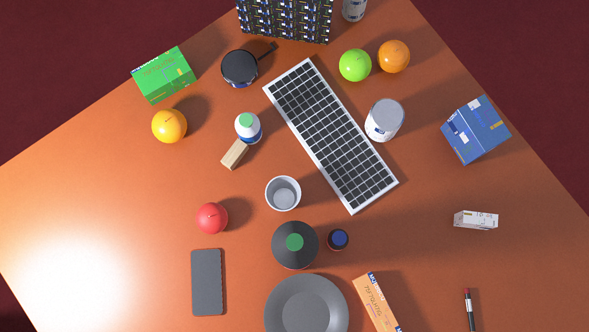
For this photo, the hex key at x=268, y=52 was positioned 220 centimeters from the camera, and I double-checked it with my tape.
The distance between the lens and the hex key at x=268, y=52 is 220 centimeters.
